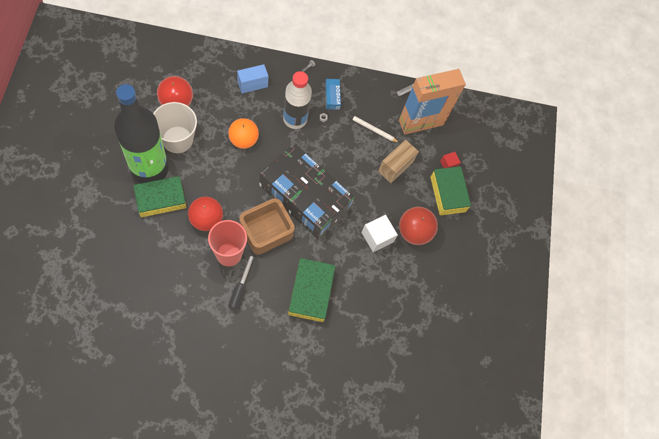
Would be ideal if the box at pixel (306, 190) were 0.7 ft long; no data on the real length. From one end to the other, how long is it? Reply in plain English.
close to 0.6 ft
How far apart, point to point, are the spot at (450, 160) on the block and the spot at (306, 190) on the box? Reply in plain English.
Just about 1.1 ft.
